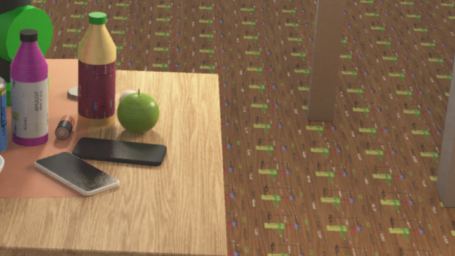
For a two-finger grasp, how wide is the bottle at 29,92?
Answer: 0.06 m
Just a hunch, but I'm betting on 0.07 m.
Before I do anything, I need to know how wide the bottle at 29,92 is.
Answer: 0.06 m
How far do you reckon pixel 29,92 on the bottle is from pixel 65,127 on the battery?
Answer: 0.1 m
